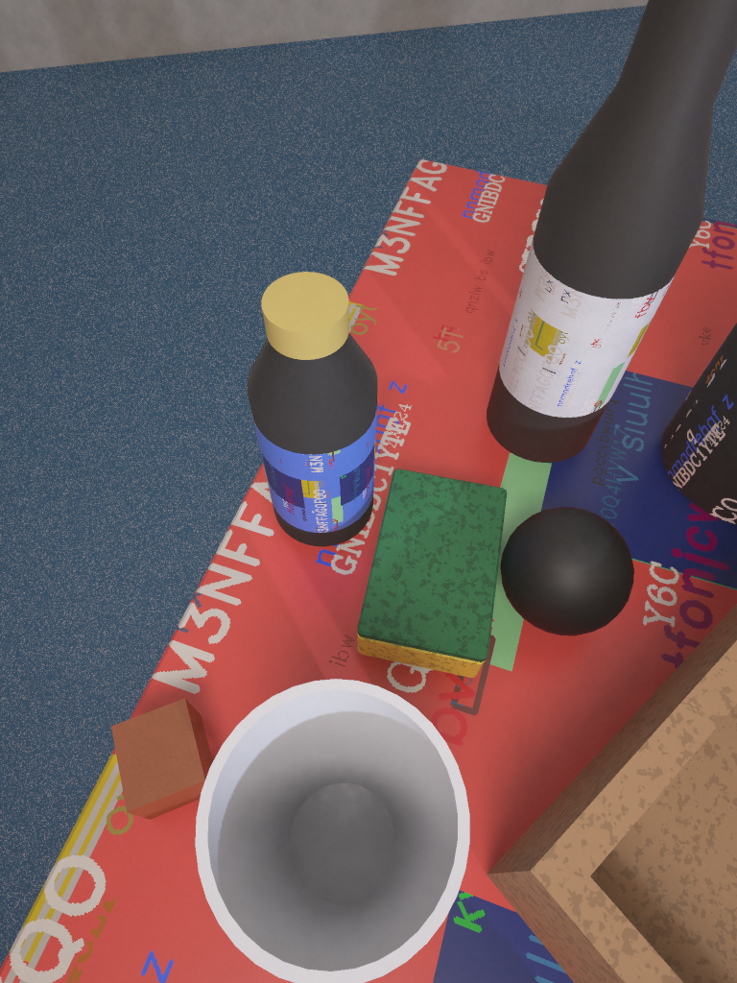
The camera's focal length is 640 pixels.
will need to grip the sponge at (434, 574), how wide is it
Something like 5.5 cm.
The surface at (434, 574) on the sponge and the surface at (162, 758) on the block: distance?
That's roughly 13.1 cm.
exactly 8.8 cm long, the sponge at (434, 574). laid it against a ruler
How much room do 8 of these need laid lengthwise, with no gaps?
It works out to 70.4 cm.
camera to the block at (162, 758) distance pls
The depth is 24.1 cm.
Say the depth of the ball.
It's 25.8 cm away.
